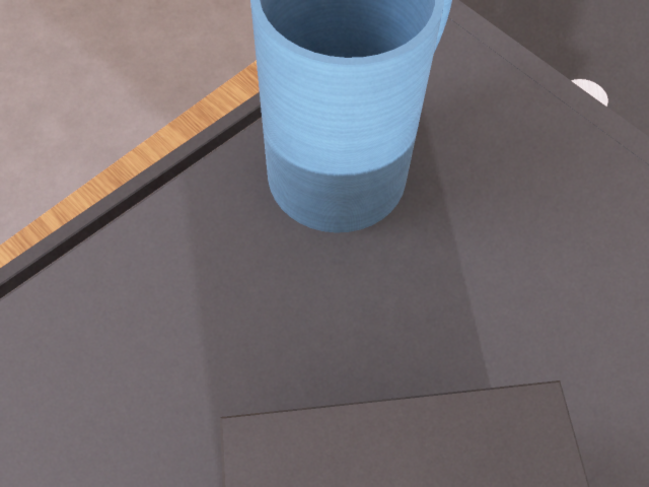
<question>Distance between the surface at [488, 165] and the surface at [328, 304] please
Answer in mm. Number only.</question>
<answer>105</answer>
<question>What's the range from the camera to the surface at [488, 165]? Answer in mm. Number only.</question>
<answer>334</answer>
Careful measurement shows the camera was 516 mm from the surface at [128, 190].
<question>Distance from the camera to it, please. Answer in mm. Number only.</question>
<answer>516</answer>
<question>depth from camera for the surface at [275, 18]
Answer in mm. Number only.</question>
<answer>266</answer>
